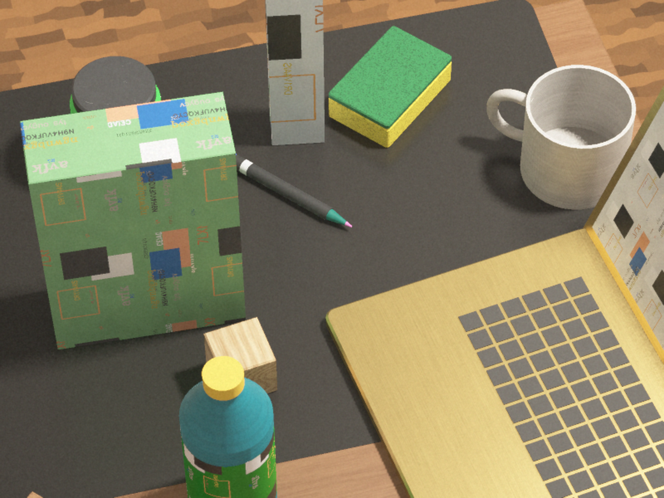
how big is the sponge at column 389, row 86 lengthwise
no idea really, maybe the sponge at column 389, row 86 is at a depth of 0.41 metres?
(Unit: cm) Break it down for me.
Distance from the camera ≈ 202.2 cm
Endpoints: (351, 128), (428, 44)
Size in the image = sqrt((428 - 351)^2 + (128 - 44)^2) = 114 px
Focal length ≈ 2300 px
Real size = distance from the camera * size in the image / focal length = 202.2 * 114 / 2300 = 10.0 cm
